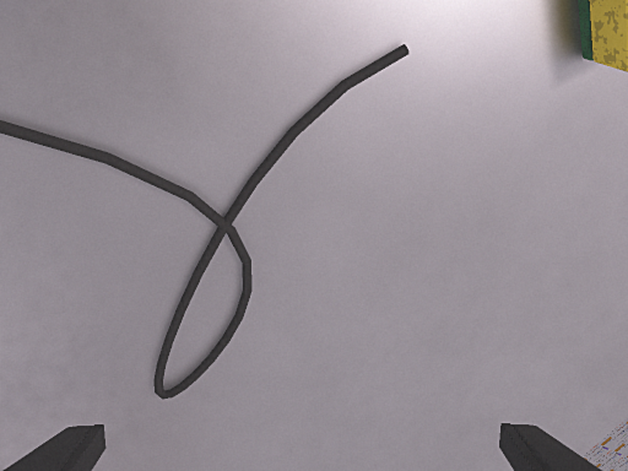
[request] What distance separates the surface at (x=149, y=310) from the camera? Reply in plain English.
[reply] 23.9 centimeters or so.
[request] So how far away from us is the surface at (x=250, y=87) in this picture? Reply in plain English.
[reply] Roughly 19.8 centimeters.
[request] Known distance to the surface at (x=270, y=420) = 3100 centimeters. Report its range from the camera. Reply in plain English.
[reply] 3100 centimeters can't be right. It looks like about 30.7 centimeters.
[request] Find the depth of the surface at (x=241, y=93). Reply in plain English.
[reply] 19.9 centimeters, roughly.
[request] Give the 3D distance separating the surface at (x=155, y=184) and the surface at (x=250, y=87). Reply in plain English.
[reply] My estimate is 5.5 centimeters.
